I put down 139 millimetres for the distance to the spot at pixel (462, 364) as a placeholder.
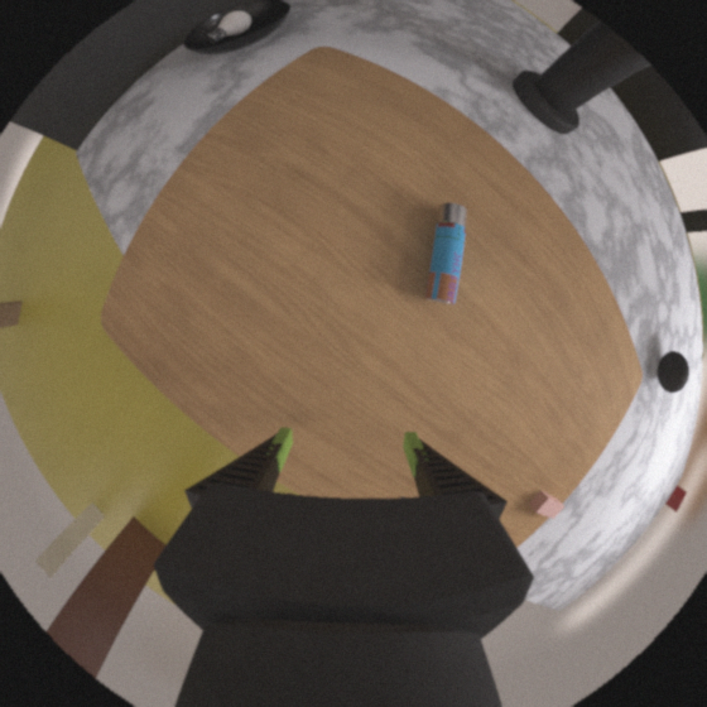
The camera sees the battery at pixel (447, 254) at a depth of 152 millimetres.
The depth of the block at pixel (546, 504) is 205 millimetres.
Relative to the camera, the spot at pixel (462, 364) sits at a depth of 187 millimetres.
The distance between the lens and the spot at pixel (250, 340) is 178 millimetres.
